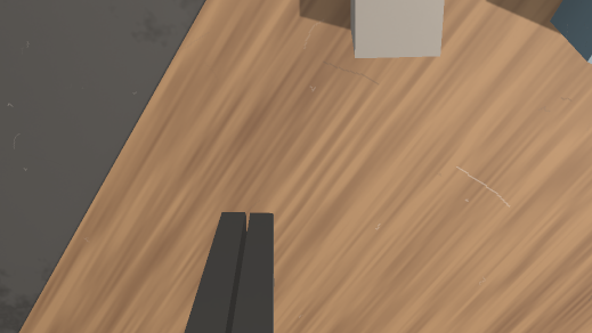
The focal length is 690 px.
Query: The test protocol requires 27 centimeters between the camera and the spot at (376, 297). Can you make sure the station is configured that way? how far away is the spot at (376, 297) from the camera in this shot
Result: 30.4 centimeters.
